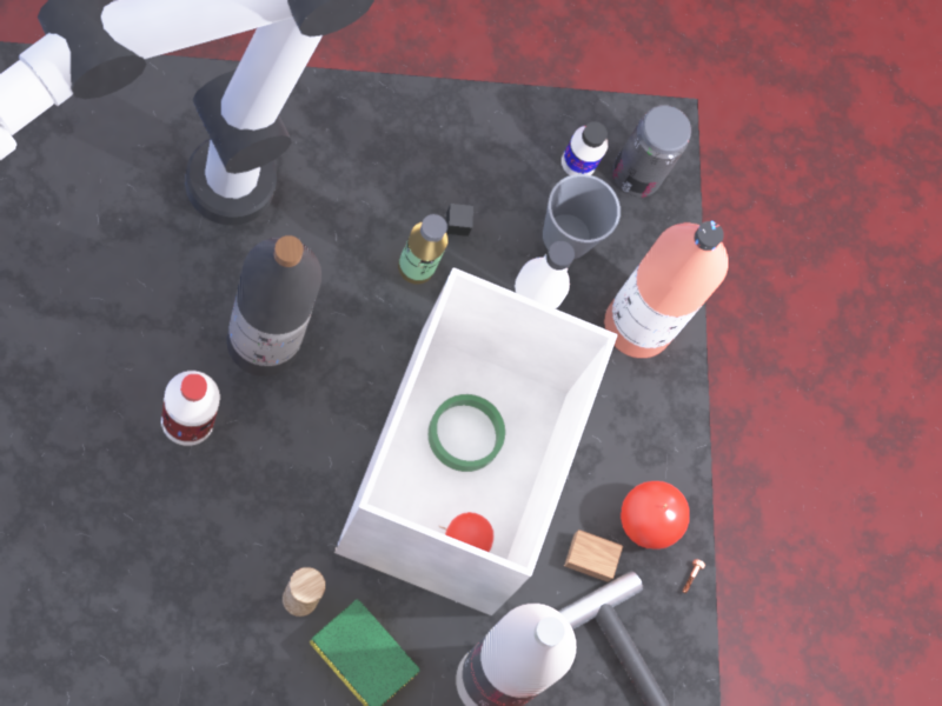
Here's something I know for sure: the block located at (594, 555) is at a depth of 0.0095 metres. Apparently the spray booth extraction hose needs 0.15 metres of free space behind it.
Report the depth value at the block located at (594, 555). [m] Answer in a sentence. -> About 2.48 metres, going by the photo. Is 0.0095 metres a typo?
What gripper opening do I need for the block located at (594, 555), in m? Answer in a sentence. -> I'd estimate 0.06 metres.
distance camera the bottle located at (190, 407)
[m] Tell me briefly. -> Depth: 2.35 metres.
